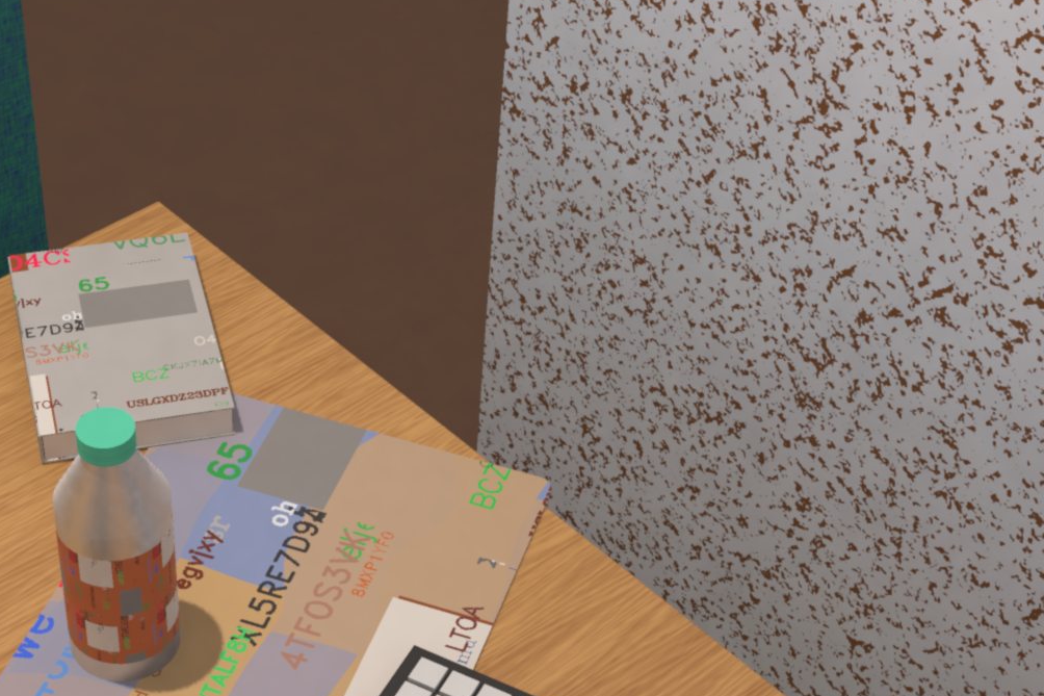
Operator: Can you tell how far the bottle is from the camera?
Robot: 42.8 inches
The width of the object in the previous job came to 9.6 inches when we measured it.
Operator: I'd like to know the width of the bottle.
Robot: 2.4 inches
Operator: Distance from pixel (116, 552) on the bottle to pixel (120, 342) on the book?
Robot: 10.4 inches
